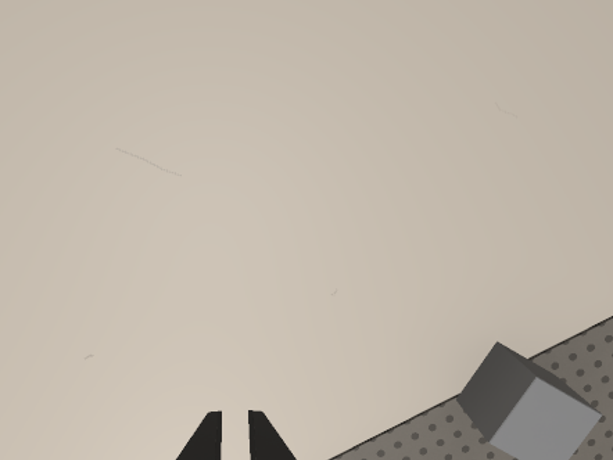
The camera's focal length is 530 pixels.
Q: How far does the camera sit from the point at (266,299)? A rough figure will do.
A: 21cm
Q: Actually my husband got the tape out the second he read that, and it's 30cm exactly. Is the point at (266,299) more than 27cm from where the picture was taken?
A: Yes
